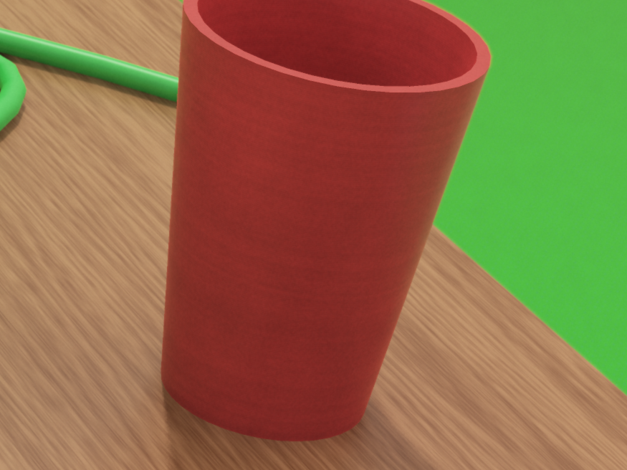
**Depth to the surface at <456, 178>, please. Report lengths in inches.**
111 inches, roughly.

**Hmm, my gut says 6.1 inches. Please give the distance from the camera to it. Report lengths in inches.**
The depth is 111 inches.

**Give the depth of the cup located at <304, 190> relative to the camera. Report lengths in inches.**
It's about 24.3 inches away.

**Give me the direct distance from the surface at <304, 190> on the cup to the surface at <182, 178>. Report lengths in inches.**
I get 1.3 inches.

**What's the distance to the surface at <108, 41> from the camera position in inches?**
Estimated at 33.2 inches.

